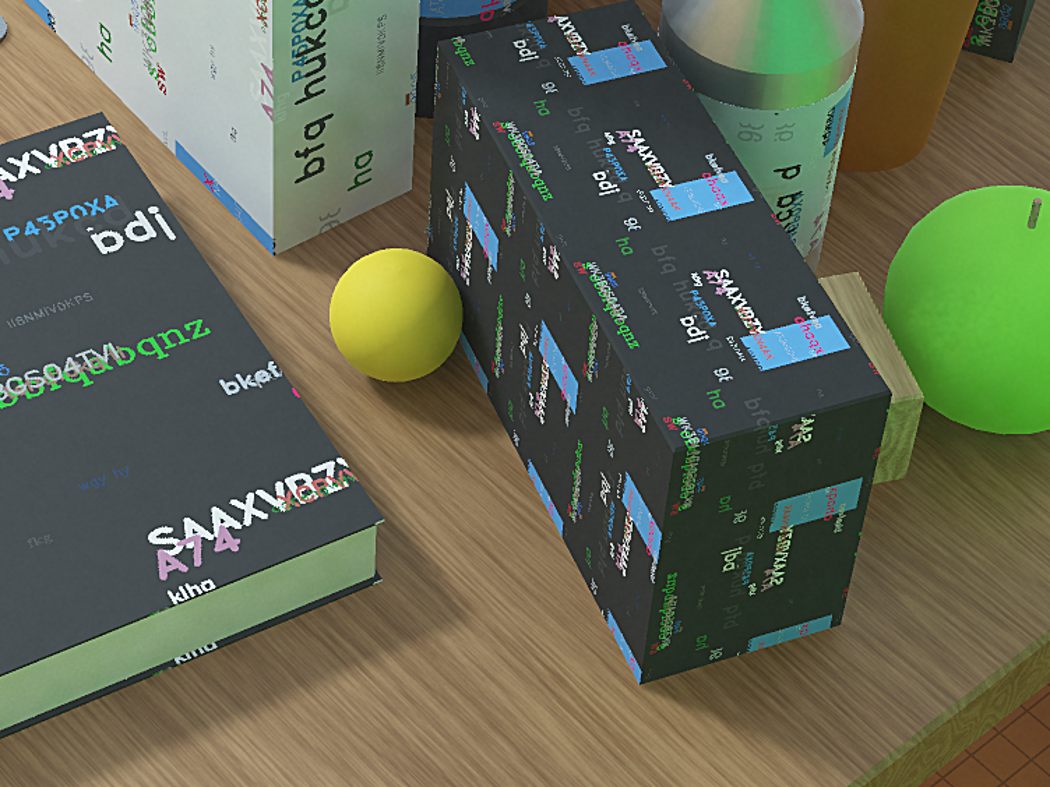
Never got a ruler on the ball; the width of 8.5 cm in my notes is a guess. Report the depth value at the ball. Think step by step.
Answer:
Physical span: about 3.9 cm
Endpoints: (349, 362), (443, 268)
Apparent span = sqrt((443 - 349)^2 + (362 - 268)^2) = 133 px
Focal length: about 2820 px
Distance = focal length * physical span / apparent span = 2820 * 3.9 / 133 = 82.7 cm
